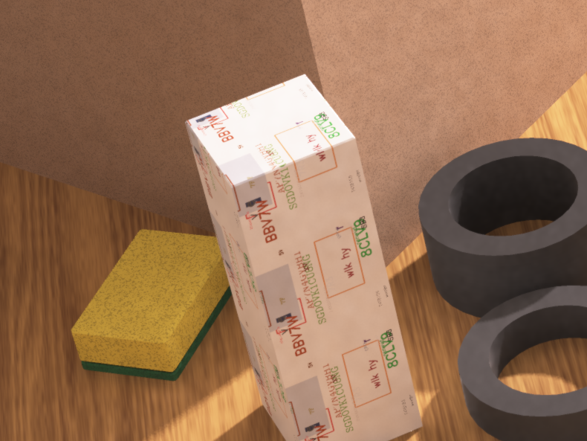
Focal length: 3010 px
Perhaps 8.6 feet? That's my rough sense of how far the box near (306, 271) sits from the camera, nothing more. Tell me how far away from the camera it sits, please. Its depth is about 5.2 feet.
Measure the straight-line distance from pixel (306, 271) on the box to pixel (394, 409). They're about 0.4 feet apart.
